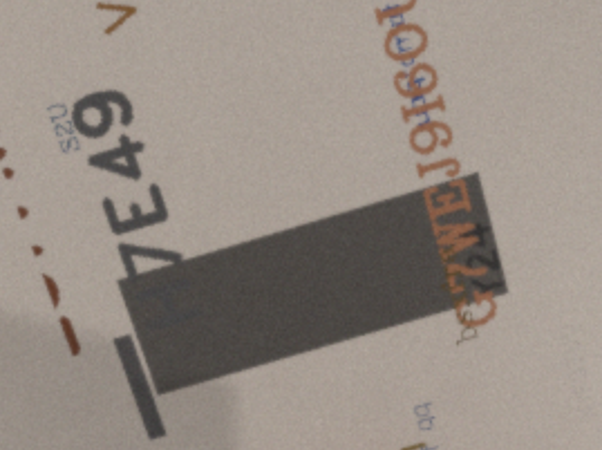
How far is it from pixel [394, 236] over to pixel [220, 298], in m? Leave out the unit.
0.044
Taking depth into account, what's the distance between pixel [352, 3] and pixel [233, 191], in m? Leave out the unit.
0.049
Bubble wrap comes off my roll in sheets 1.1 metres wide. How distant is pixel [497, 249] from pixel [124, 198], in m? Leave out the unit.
0.088
